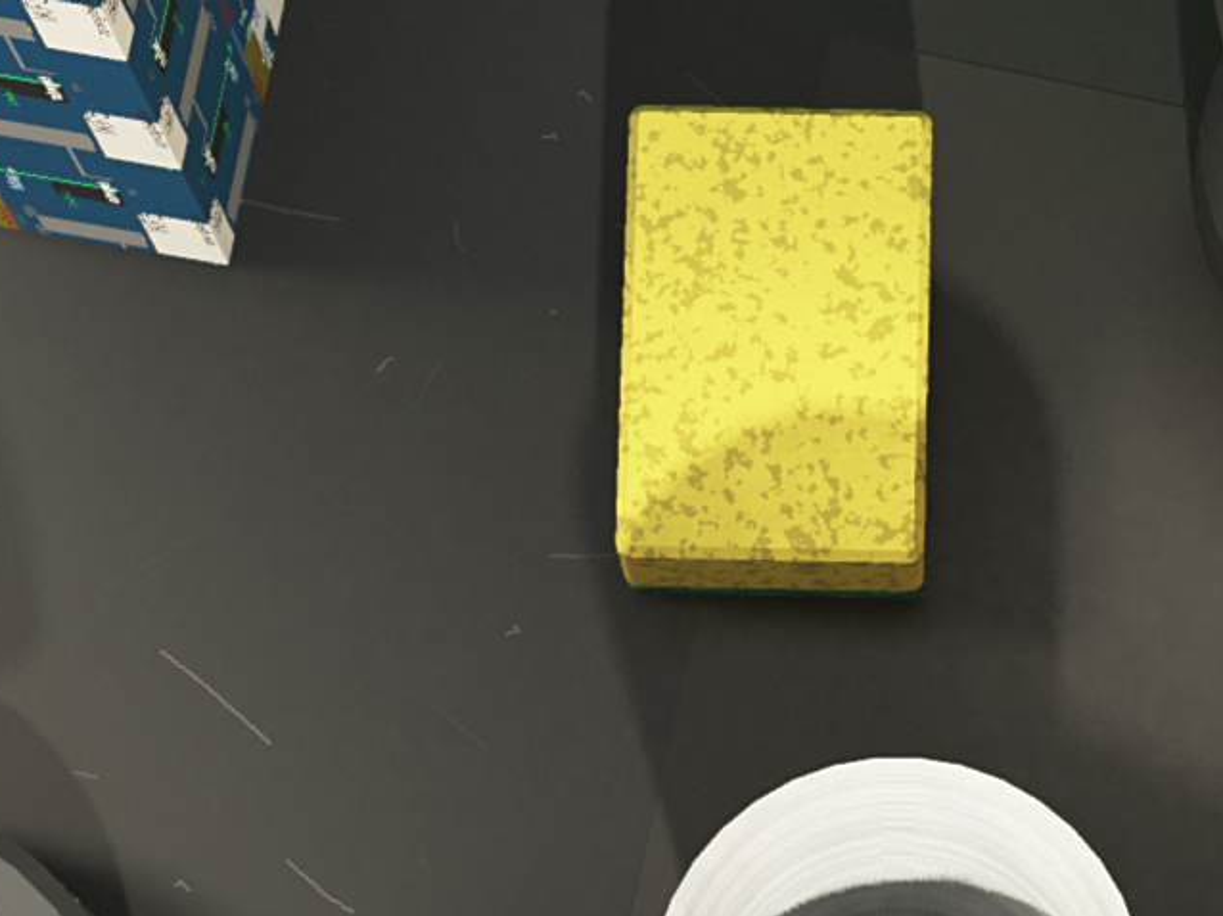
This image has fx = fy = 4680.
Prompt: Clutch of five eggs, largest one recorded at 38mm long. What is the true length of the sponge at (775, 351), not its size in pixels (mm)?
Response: 99

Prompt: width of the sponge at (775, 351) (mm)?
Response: 61

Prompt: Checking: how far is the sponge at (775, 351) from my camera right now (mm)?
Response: 943

